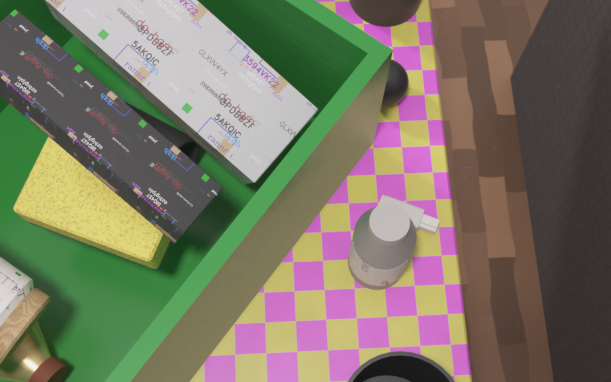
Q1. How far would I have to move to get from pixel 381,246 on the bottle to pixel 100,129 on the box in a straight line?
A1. Roughly 221 millimeters.

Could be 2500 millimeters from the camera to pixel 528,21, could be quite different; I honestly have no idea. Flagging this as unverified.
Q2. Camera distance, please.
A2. Roughly 1604 millimeters.

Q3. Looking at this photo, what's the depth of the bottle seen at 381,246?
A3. Roughly 658 millimeters.

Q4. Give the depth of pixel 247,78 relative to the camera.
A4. Roughly 657 millimeters.

